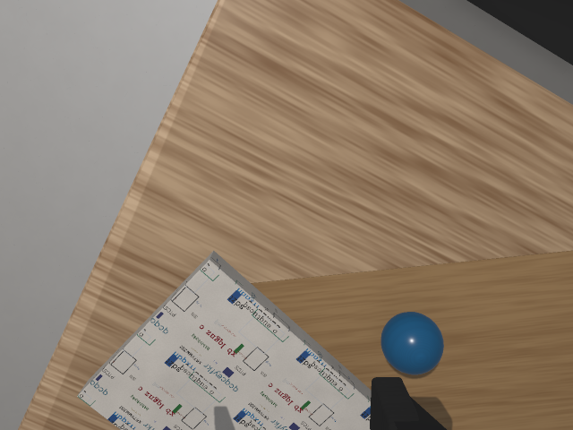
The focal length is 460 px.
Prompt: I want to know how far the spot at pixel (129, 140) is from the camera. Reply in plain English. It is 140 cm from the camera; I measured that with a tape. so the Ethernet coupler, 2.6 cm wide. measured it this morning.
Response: The spot at pixel (129, 140) is at a depth of 140 cm.

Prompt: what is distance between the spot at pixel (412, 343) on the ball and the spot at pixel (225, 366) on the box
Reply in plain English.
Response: The vector from the spot at pixel (412, 343) on the ball to the spot at pixel (225, 366) on the box has a length of 15.6 cm.

